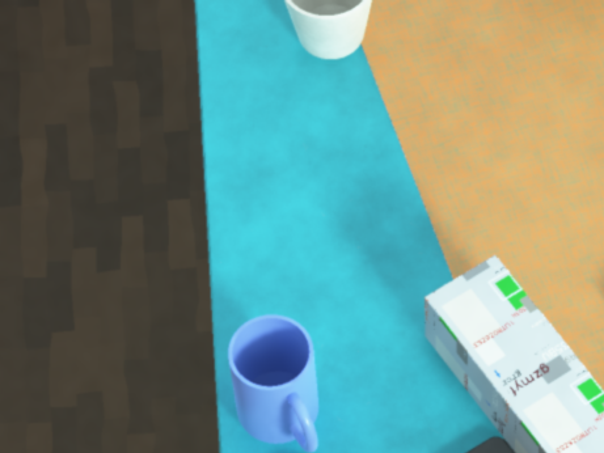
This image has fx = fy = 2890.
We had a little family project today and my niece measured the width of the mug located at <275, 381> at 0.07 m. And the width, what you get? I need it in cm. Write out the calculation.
True size = 7.0 cm (as stated)
So the width is 7.0 cm.
